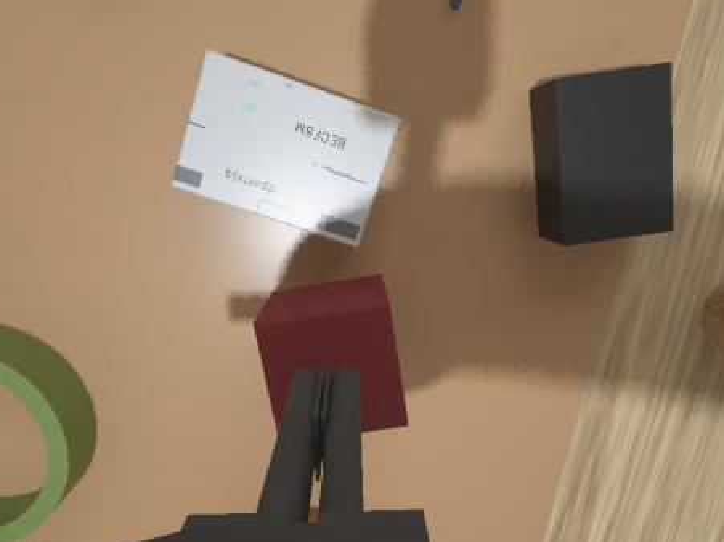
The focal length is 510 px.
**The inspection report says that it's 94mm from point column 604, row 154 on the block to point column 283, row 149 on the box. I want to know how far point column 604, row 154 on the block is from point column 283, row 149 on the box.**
94mm

